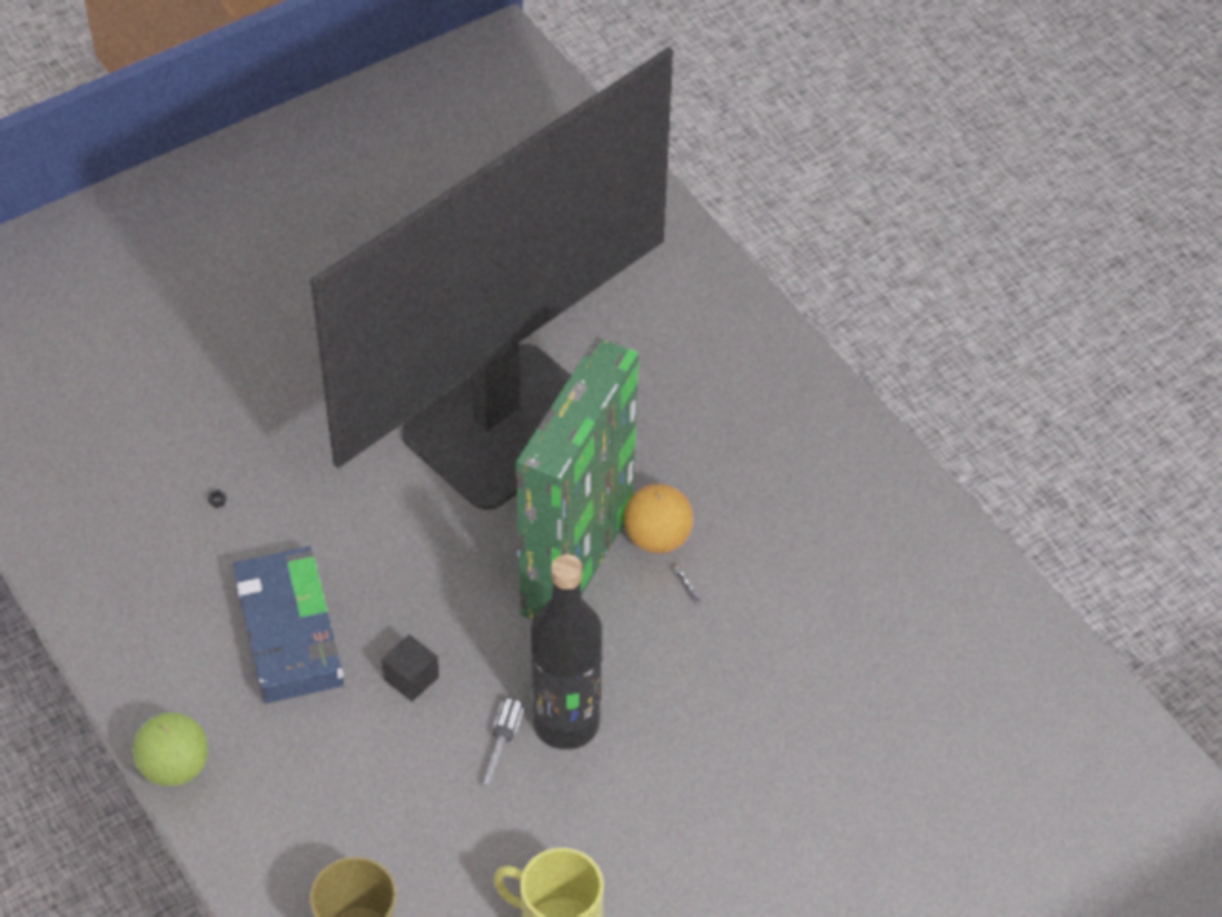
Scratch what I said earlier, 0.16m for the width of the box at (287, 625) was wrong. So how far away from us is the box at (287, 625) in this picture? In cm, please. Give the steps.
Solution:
True span: about 9.0 cm
Edges: (249, 633), (327, 615)
Apparent span = sqrt((327 - 249)^2 + (633 - 615)^2) = 80 px
Focal length: about 2410 px
Depth = focal length * true span / apparent span = 2410 * 9.0 / 80 = 271.1 cm
